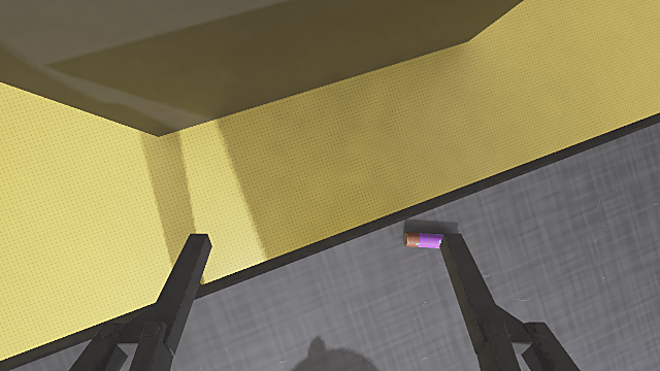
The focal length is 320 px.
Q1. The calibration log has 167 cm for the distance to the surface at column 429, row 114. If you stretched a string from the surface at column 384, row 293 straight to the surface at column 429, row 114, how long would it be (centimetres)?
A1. approximately 150 cm

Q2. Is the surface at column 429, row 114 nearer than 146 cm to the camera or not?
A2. nope

